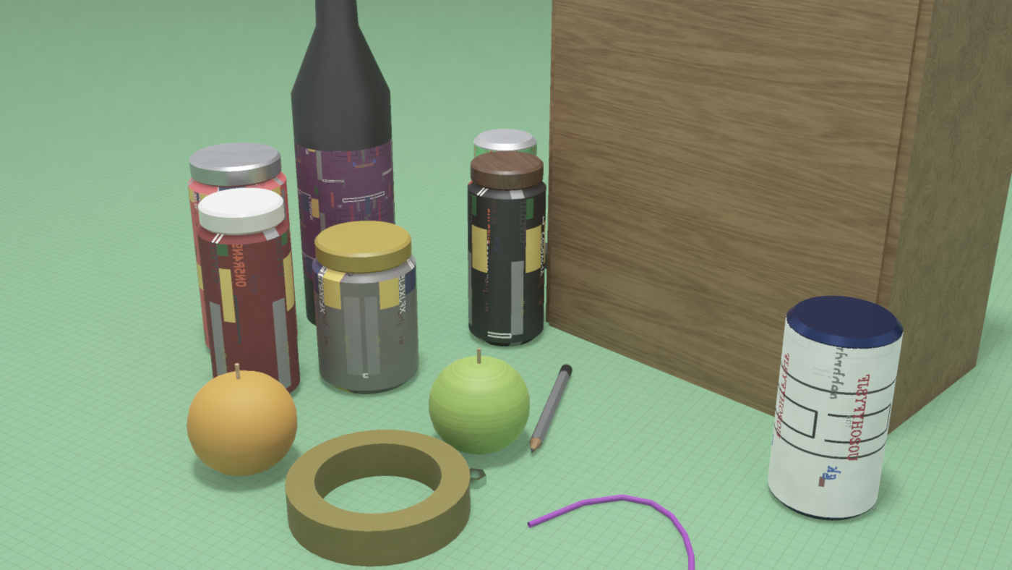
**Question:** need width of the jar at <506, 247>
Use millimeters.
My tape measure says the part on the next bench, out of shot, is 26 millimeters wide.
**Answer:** Looks like 58 millimeters.

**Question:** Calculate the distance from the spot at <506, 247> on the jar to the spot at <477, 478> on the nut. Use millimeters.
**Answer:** The distance is about 208 millimeters.

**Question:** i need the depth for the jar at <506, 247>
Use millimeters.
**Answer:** Close to 870 millimeters.

